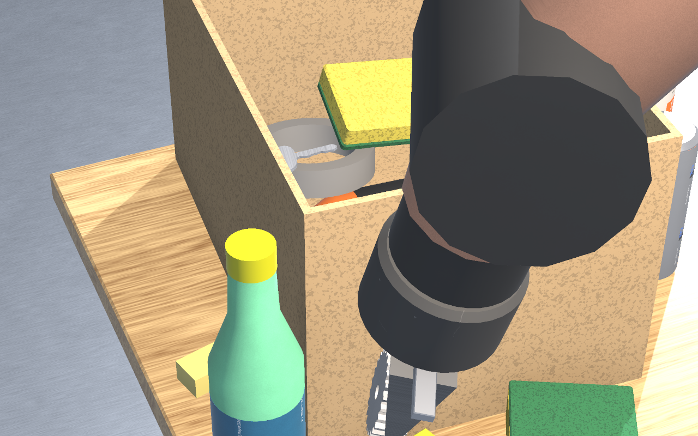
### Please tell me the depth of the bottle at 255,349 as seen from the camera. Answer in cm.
91.6 centimetres.

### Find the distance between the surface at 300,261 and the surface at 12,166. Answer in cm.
187.5 centimetres.

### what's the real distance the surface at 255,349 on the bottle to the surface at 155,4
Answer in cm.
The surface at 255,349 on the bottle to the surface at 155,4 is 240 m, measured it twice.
240 m can't be right. It looks like about 236.6 centimetres.

